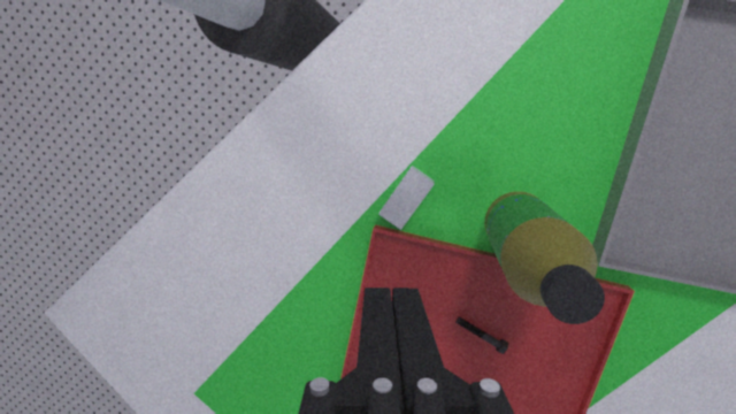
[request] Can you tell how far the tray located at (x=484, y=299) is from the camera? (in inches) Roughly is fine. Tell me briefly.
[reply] The depth is 16in.
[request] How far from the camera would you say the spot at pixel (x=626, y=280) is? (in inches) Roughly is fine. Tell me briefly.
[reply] Maybe 15in.
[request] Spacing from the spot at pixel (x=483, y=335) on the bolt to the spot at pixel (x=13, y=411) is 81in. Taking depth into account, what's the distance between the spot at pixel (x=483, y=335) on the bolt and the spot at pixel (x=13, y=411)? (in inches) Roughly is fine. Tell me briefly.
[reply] The answer is 81in.
